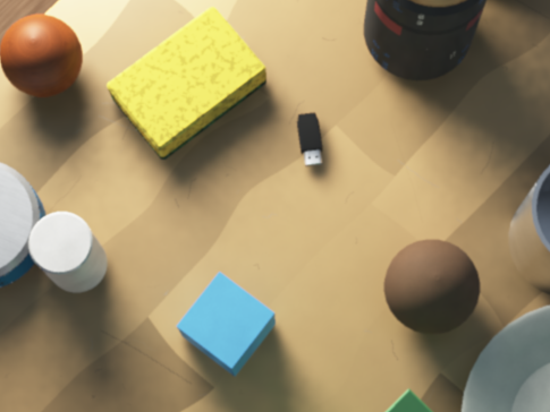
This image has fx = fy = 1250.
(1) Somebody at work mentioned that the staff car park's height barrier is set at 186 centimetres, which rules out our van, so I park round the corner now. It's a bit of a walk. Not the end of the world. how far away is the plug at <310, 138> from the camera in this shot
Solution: 86.7 centimetres.
